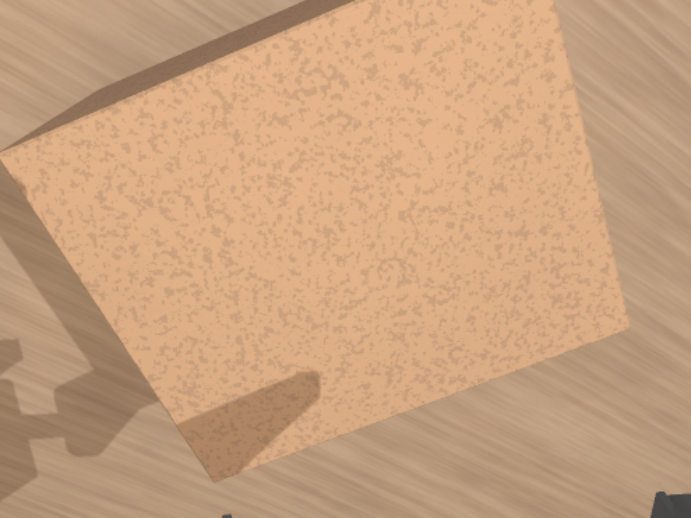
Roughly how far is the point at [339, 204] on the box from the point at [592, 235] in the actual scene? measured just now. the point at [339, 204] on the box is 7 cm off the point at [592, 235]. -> 7 cm
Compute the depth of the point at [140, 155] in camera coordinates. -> 15.6 cm
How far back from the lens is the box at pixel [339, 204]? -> 16.5 cm
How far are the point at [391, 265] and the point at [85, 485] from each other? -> 22.4 cm
